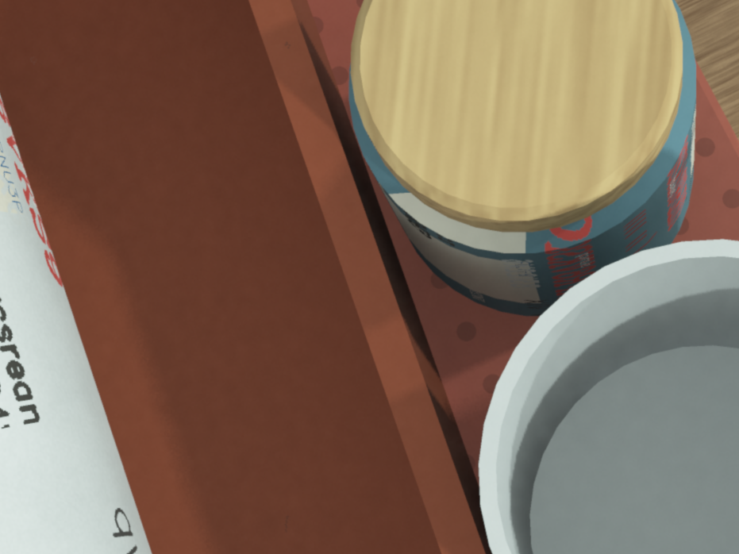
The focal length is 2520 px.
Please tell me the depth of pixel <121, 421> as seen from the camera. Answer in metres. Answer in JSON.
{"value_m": 0.556}
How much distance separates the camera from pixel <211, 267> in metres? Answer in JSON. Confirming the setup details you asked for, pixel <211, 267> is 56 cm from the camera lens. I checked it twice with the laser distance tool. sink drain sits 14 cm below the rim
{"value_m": 0.56}
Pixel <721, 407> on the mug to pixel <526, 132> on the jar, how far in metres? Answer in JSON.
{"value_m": 0.11}
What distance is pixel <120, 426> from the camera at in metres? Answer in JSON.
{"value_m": 0.556}
